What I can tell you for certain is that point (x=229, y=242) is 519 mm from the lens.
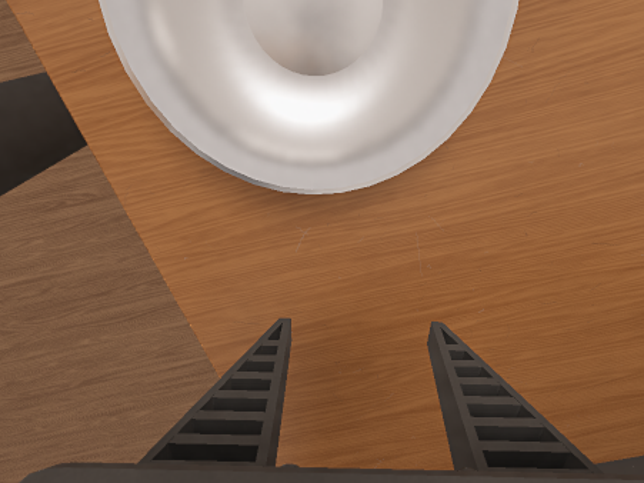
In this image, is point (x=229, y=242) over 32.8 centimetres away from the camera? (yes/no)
yes
